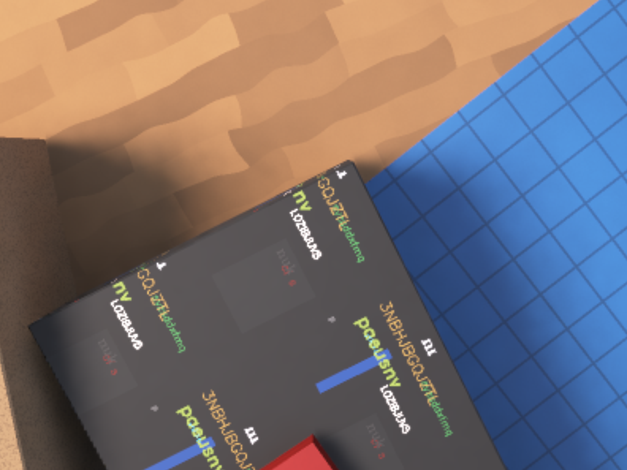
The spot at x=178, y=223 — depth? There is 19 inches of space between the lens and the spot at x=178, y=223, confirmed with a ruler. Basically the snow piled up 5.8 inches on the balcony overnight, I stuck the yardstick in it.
19 inches
